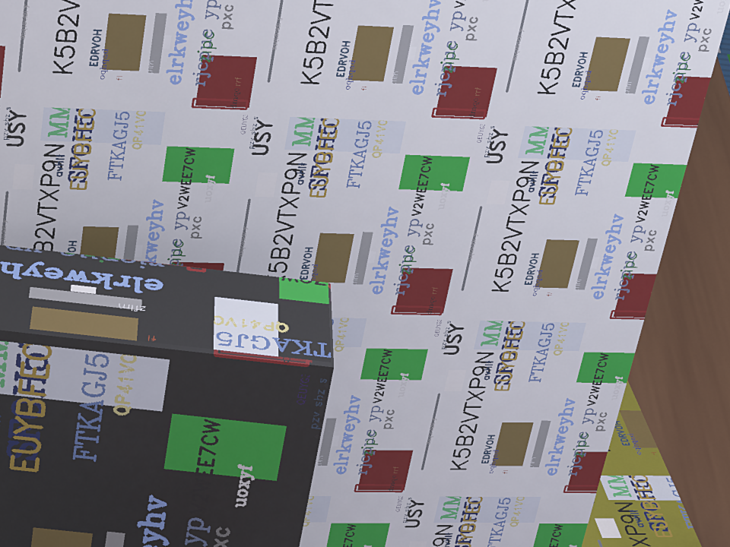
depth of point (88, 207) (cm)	64.5
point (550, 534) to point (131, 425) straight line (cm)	17
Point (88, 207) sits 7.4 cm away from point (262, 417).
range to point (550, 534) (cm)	74.5
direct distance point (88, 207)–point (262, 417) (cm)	7.4
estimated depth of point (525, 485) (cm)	73.2
